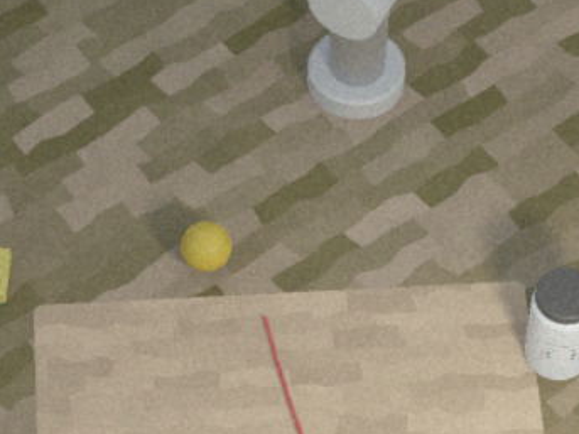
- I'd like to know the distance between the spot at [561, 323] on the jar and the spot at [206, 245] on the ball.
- Straight line: 0.42 metres.
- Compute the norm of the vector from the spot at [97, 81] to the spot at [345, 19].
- Approximately 0.34 metres.
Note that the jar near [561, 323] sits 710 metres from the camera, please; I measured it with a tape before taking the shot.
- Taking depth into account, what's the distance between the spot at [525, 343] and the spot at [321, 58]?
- Close to 0.45 metres.
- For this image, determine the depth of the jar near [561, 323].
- That 710 metres doesn't fit this picture. I'd estimate 3.29 metres.
